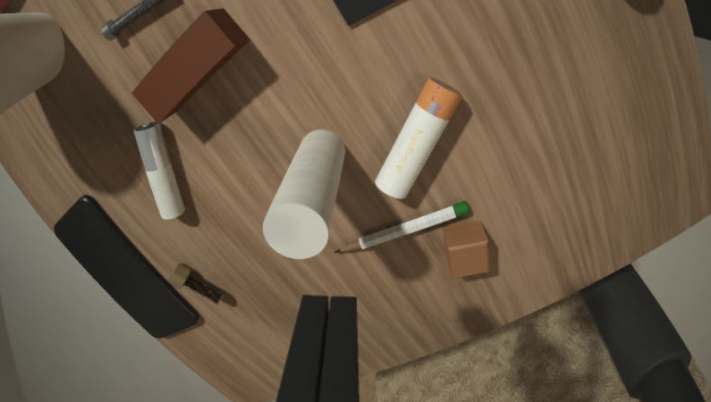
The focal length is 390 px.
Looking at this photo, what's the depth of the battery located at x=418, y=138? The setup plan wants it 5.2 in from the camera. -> 8.2 in
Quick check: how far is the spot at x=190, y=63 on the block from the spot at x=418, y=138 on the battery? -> 5.1 in
